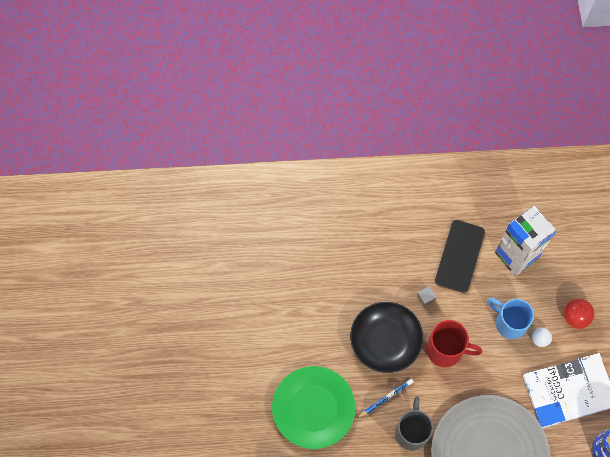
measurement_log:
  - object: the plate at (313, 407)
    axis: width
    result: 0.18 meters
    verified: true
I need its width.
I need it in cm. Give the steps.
Physical size ~ 18.0 cm (from the question)
There's nothing to calculate: the width is 18.0 cm.
